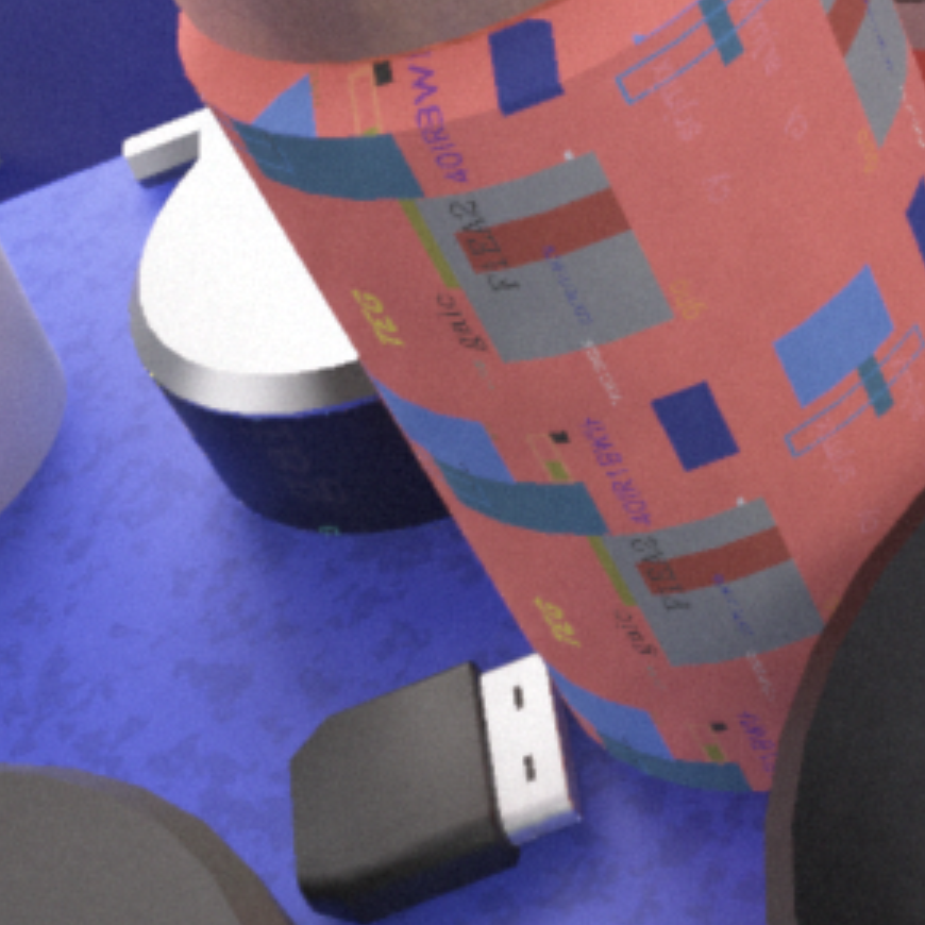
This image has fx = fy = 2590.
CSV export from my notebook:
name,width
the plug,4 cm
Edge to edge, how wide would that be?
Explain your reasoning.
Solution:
True span: about 4.0 cm (given)
No estimate is needed, so the answer is 4.0 cm.
